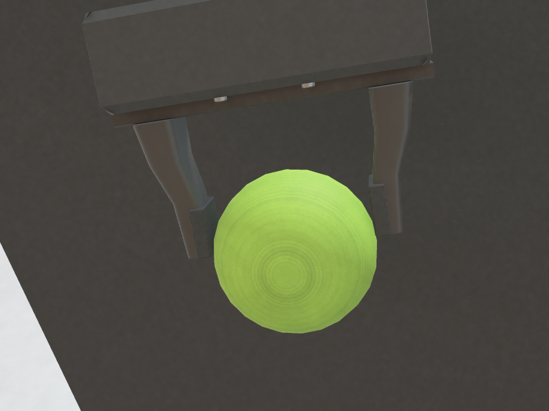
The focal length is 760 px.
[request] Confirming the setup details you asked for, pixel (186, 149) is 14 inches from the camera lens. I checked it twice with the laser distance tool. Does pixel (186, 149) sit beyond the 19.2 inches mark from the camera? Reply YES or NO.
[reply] NO
